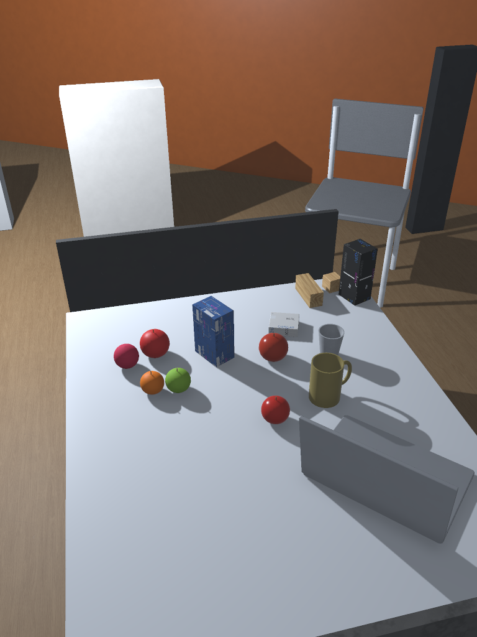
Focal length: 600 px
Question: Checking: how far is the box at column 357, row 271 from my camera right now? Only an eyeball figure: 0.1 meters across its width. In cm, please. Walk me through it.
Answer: Real size ≈ 9.8 cm
Edge pixels: (341, 270), (373, 273)
Apparent size = √((373 - 341)² + (273 - 270)²) = 32 px
Depth = focal length · real size / apparent size = 600 · 9.8 / 32 = 183.8 cm
